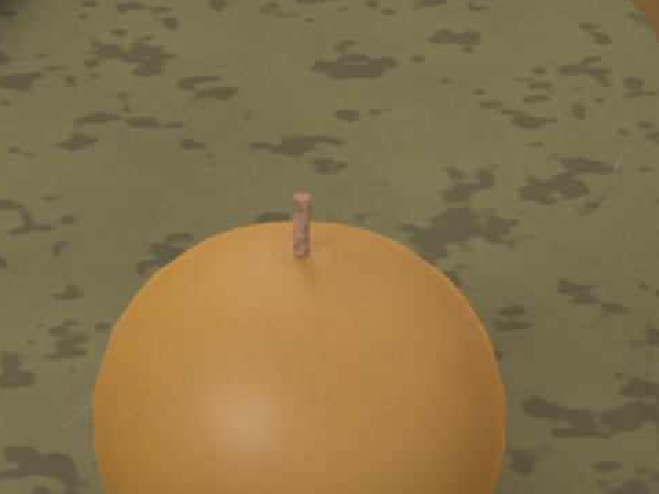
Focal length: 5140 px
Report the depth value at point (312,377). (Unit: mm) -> about 771 millimetres
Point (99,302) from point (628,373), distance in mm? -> about 93 millimetres
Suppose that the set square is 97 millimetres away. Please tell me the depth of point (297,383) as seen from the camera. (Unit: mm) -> about 771 millimetres
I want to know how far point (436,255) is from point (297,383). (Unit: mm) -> about 141 millimetres
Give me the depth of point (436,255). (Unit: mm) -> about 908 millimetres
